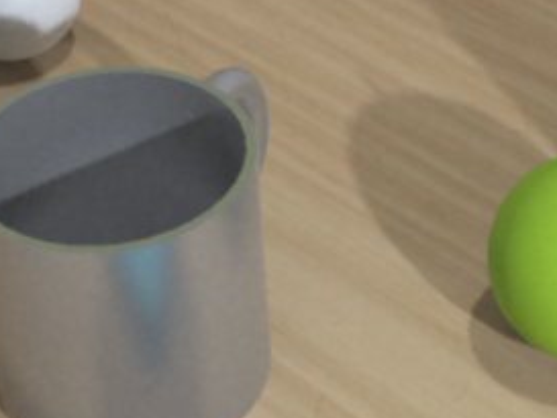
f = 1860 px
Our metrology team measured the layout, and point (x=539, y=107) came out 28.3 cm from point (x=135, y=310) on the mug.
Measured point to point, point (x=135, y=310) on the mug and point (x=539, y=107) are 28.3 cm apart.
